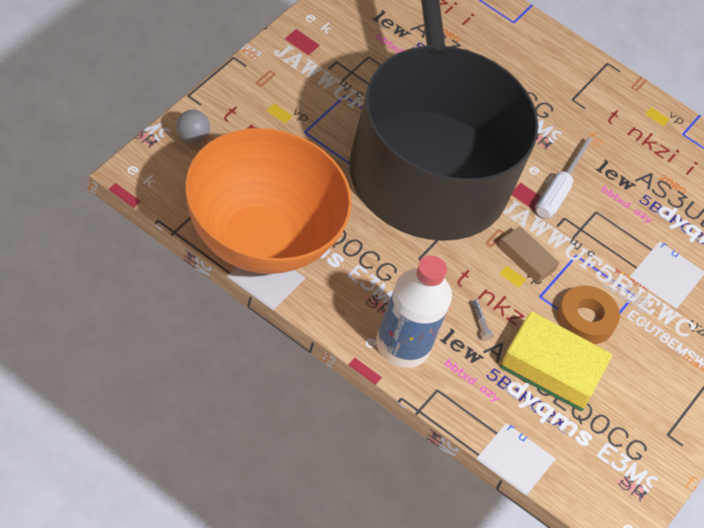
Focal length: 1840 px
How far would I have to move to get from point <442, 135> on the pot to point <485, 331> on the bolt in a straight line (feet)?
0.9 feet or so.
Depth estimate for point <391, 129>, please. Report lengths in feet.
Looks like 7.2 feet.
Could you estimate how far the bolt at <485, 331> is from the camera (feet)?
Roughly 6.7 feet.
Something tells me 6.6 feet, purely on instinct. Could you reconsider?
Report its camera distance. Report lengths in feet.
Approximately 6.7 feet.
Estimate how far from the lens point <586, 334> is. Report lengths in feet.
Its depth is about 6.7 feet.
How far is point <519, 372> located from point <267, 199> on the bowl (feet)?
I get 1.1 feet.
